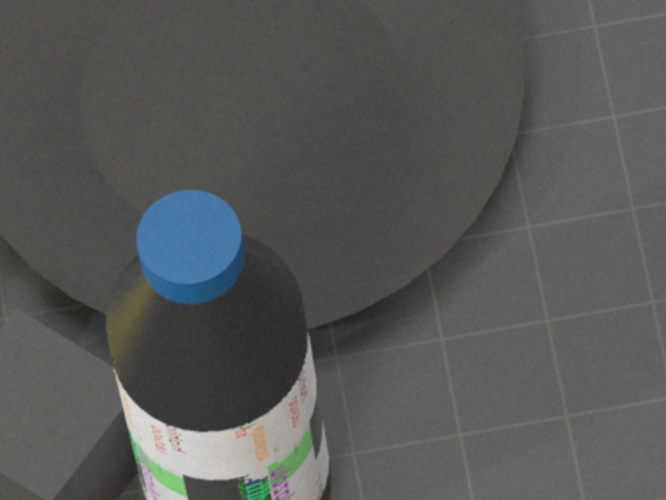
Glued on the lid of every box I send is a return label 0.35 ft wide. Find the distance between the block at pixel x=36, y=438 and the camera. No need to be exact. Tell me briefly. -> Estimated at 6 ft.
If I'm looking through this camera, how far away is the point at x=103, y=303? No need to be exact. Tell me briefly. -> The camera is 6 ft from the point at x=103, y=303.
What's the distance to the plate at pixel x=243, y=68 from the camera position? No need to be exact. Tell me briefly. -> 6 ft, roughly.
